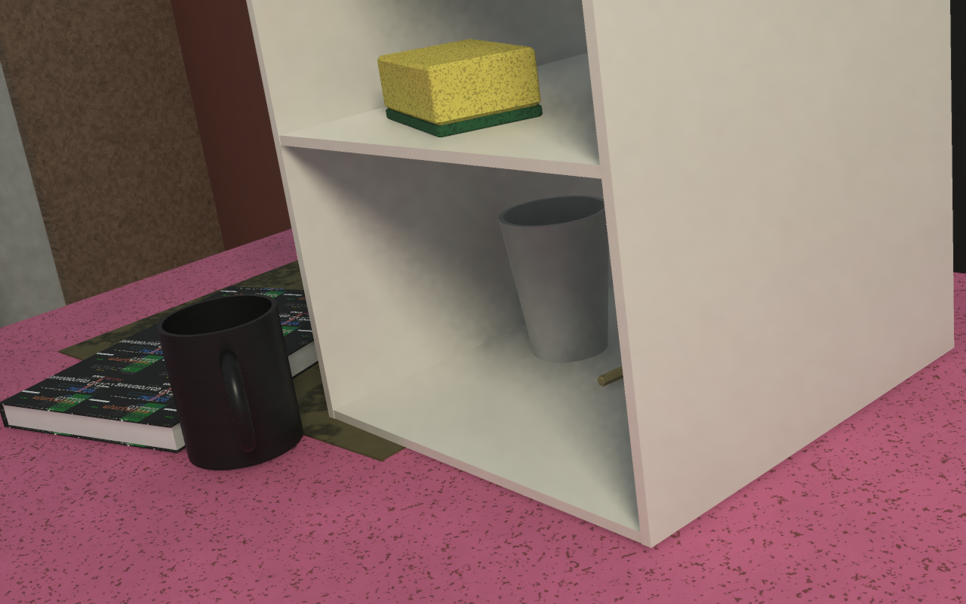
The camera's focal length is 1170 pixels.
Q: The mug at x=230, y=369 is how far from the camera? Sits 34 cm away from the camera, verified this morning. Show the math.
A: Distance from the camera ≈ 34.0 cm (as stated)
There's nothing to calculate: the depth is 34.0 cm.
